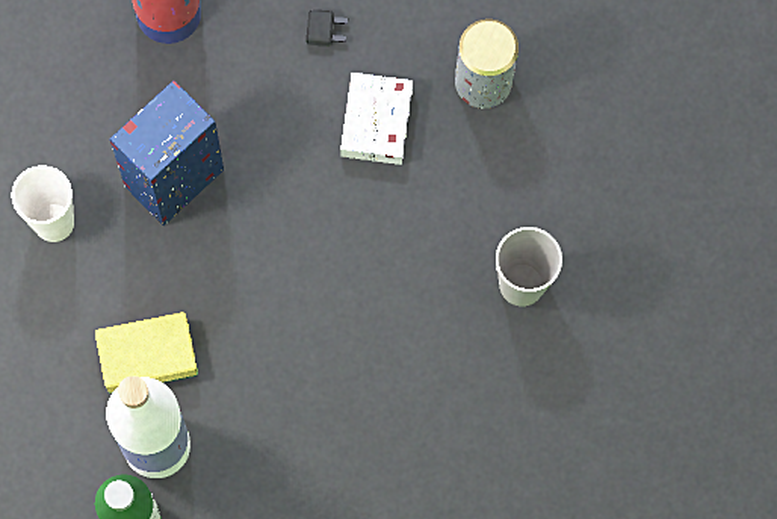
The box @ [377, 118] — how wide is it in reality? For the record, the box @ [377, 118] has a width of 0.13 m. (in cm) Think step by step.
Actual span ≈ 13.0 cm, as given
No estimate is needed, so the answer is 13.0 cm.
